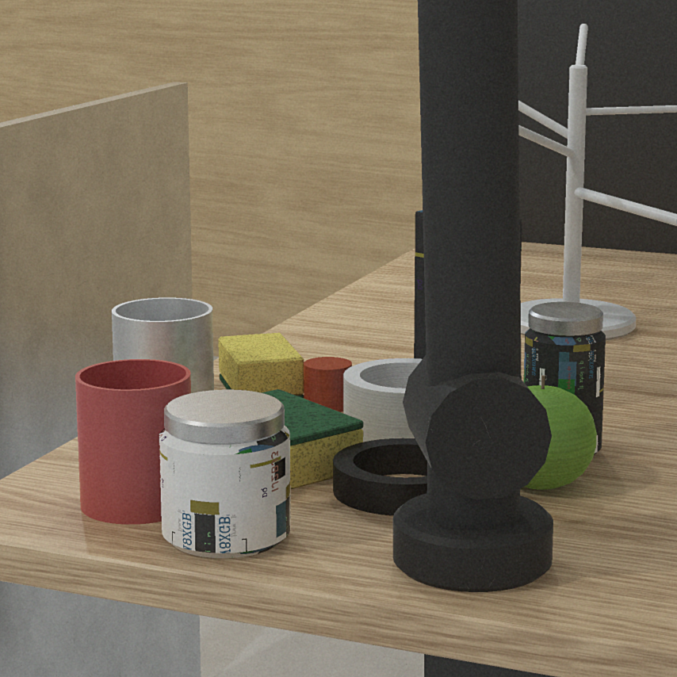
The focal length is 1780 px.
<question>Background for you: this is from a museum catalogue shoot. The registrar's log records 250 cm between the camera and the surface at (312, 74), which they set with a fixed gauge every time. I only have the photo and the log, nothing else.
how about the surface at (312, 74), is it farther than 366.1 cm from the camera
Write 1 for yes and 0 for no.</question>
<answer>0</answer>
